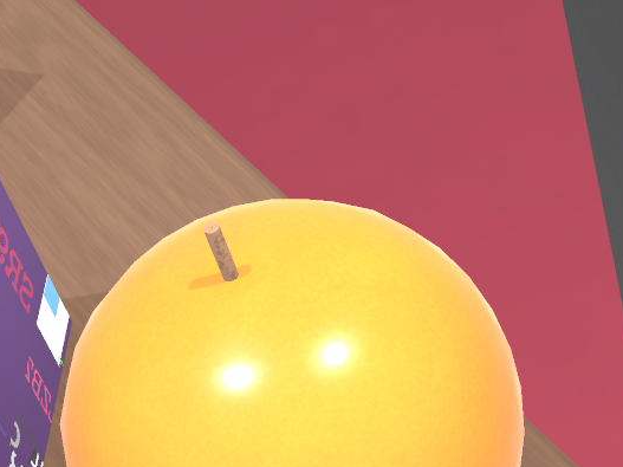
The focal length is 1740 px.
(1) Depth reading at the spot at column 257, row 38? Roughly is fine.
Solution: ~1.75 m
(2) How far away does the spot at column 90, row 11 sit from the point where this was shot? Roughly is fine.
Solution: ~1.87 m
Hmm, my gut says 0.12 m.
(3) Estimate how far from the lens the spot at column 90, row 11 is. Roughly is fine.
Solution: ~1.87 m
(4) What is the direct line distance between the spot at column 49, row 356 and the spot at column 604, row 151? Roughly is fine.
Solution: ~0.62 m
